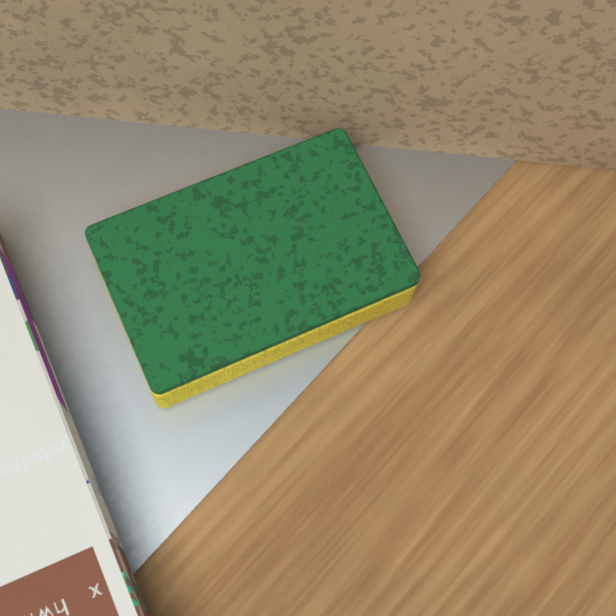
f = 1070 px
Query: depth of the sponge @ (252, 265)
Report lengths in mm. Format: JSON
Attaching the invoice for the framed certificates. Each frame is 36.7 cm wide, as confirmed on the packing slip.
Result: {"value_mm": 394}
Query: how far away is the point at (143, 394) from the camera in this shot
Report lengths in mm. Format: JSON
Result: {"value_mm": 404}
